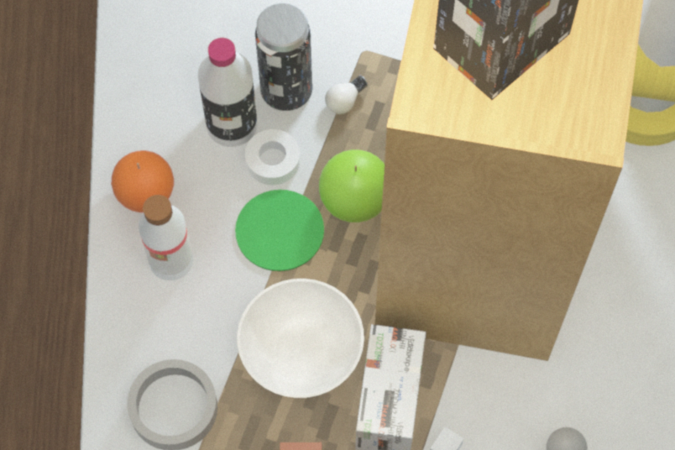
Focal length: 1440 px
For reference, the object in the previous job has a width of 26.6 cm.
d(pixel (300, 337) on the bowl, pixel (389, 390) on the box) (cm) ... 14.3
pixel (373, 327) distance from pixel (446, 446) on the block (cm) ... 14.6
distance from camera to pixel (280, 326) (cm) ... 158.6
